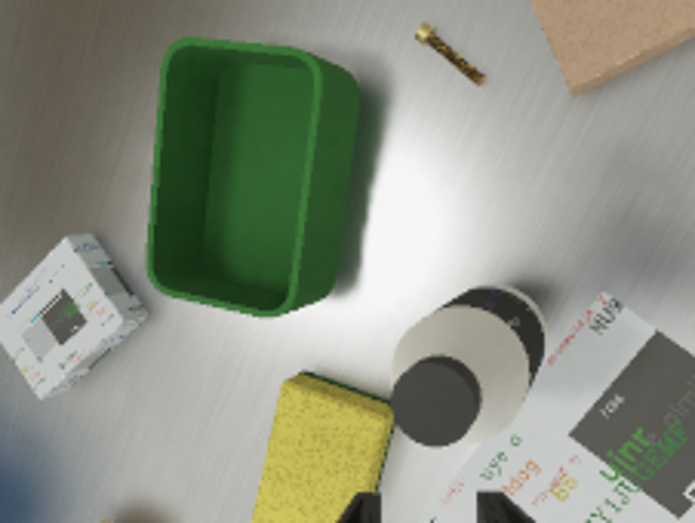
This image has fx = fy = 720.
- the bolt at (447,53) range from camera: 35 centimeters
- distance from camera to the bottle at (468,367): 25 centimeters
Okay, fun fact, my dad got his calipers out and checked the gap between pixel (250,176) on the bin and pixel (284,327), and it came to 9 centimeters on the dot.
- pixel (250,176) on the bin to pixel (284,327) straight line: 9 centimeters
